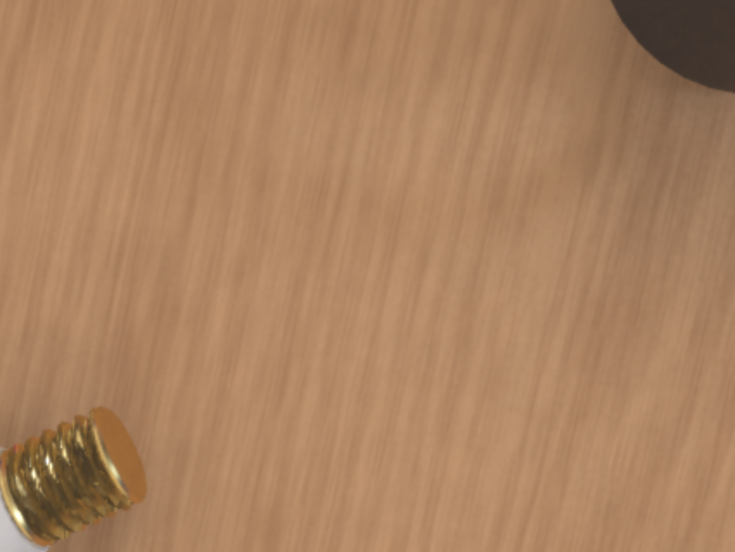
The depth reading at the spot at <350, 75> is 9.5 inches.
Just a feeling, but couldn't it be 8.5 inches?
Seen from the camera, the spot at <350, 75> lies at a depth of 9.5 inches.
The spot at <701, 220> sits 9.7 inches from the camera.
